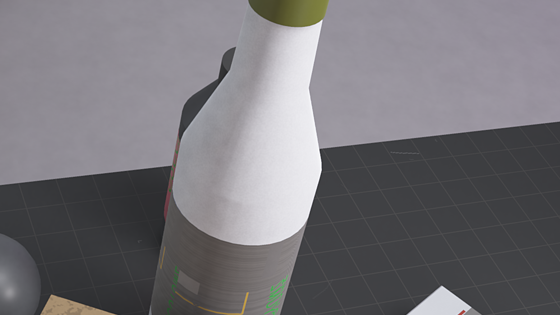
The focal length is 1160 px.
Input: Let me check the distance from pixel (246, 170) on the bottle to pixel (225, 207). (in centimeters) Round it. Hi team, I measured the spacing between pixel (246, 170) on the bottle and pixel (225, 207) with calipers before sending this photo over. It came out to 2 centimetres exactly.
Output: 2
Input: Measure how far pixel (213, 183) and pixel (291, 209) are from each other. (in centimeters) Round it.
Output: 4
